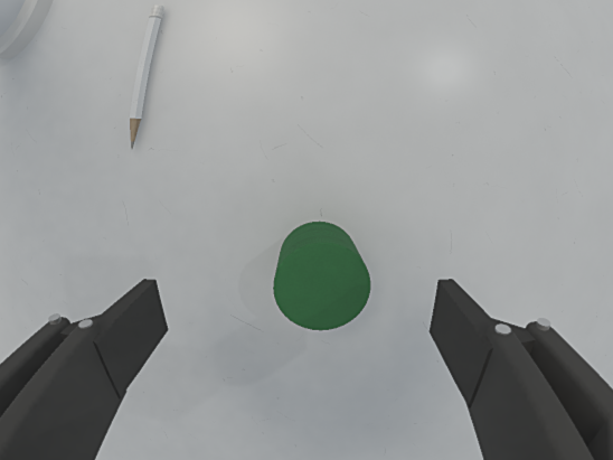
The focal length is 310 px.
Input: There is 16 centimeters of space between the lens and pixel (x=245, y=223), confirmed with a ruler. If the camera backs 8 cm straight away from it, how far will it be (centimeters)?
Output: 24 cm
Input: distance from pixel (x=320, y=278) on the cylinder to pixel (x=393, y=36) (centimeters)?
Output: Approx. 12.7 cm
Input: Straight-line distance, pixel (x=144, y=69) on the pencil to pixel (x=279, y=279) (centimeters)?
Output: Approx. 12.7 cm
